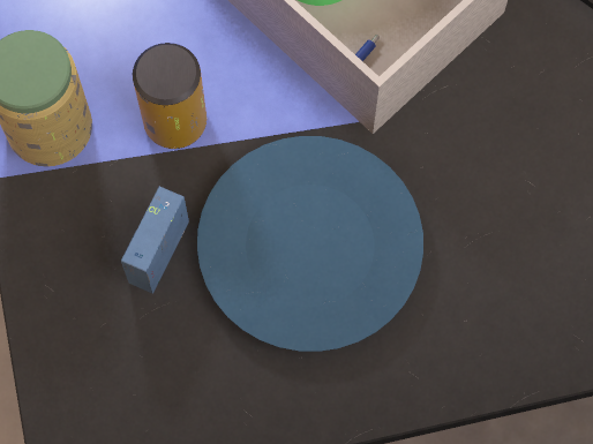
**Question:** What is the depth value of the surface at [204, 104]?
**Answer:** Approx. 1.5 m.

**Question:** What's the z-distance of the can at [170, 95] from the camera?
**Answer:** Approx. 1.4 m.

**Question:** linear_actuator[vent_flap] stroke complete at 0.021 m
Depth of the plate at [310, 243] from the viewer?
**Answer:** Approx. 1.5 m.

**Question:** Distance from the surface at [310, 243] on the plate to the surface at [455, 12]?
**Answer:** Approx. 0.3 m.

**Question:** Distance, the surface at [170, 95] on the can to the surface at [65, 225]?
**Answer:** Approx. 0.2 m.

